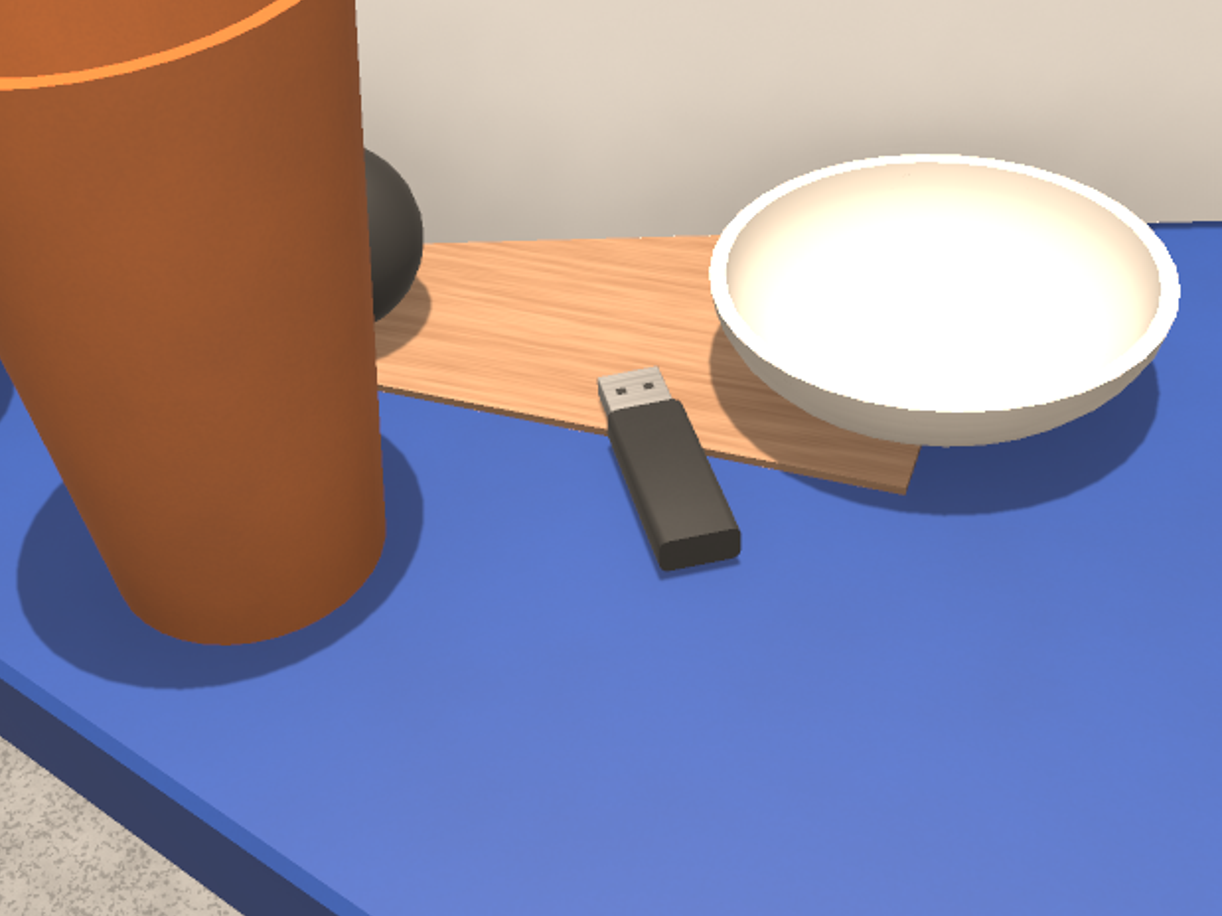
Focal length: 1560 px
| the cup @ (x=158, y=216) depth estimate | 20.4 cm |
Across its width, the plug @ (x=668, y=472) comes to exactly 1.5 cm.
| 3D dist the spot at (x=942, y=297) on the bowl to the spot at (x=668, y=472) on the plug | 7.6 cm |
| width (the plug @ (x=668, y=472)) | 1.5 cm |
